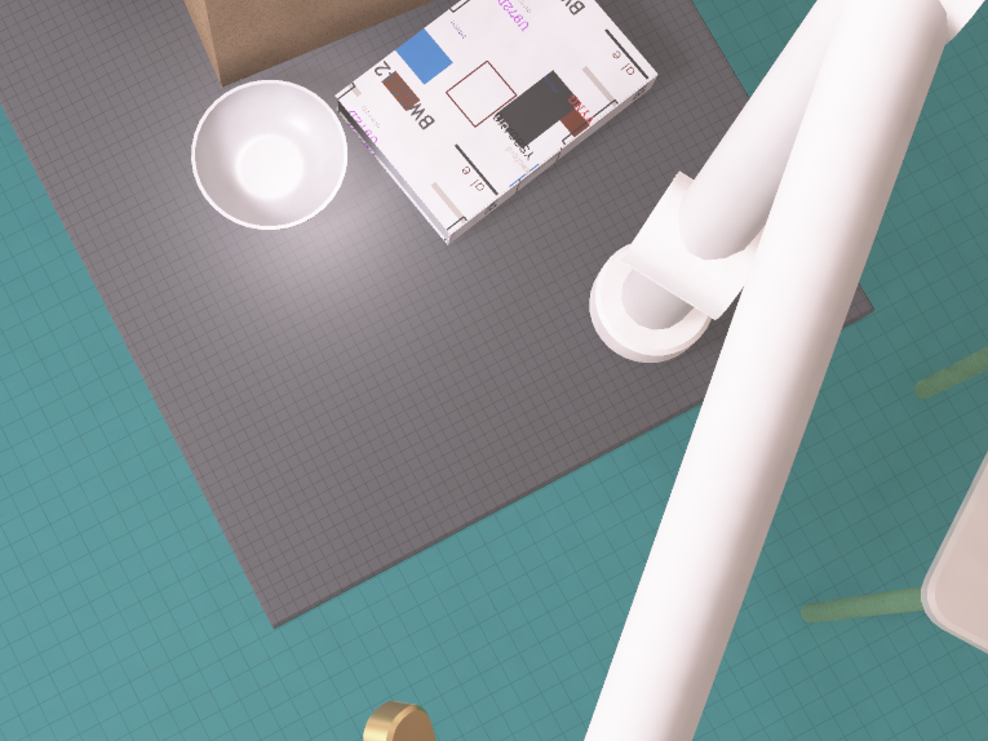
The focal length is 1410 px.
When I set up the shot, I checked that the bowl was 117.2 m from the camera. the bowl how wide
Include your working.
117.2 m can't be right, so I'll go by the picture.
Distance from the camera ≈ 117.2 cm
Edges: (191, 155), (346, 155)
Apparent size = 346 - 191 = 155 px
Physical size = distance from the camera × apparent size / focal length = 117.2 × 155 / 1410 = 12.9 cm
